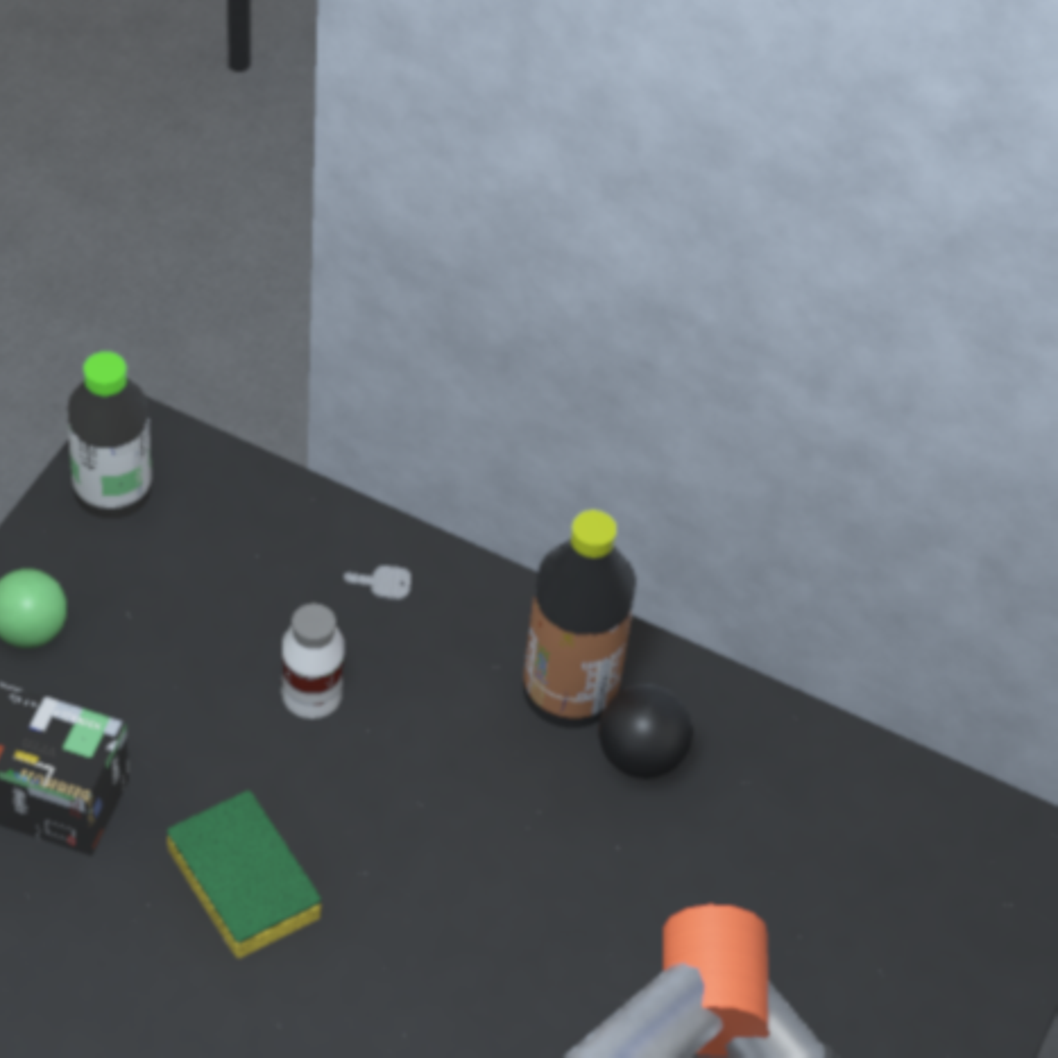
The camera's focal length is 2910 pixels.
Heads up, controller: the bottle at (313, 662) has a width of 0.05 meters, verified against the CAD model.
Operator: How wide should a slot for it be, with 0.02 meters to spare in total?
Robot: 0.07 meters
